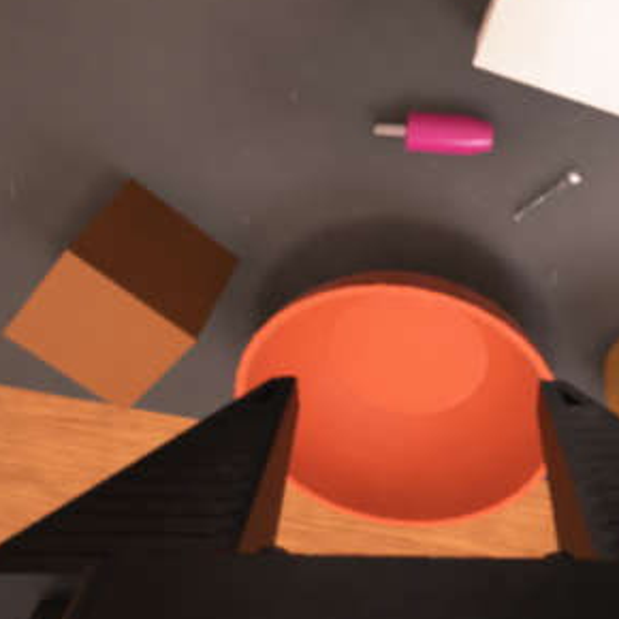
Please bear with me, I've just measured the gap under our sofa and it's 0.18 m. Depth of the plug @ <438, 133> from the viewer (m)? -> 0.23
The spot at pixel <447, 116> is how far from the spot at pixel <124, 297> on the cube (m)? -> 0.11
